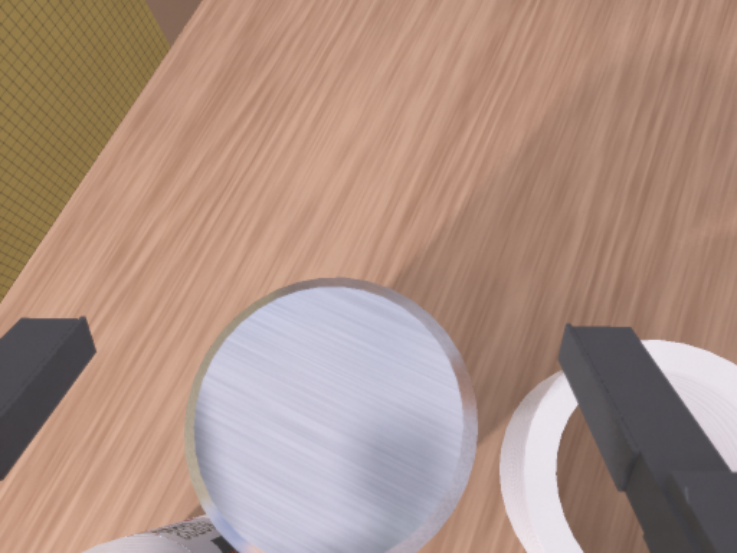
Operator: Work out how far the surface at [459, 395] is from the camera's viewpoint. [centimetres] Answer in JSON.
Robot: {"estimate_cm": 13}
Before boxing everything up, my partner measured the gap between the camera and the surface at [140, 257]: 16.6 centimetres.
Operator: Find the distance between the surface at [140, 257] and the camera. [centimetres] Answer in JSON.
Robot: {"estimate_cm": 16.6}
